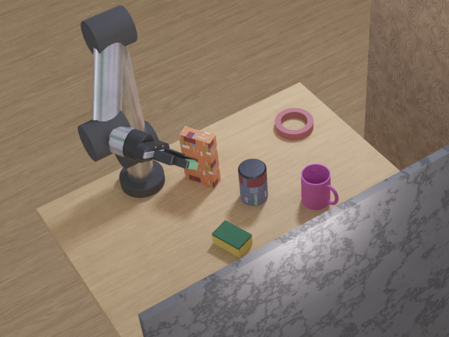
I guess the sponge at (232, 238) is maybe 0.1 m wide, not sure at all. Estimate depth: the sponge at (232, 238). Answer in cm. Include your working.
Physical span: about 6.6 cm
Opposite edges: (225, 250), (238, 227)
Apparent span = sqrt((238 - 225)^2 + (250 - 227)^2) = 26 px
Focal length: about 890 px
Distance from the camera = focal length * physical span / apparent span = 890 * 6.6 / 26 = 225.9 cm
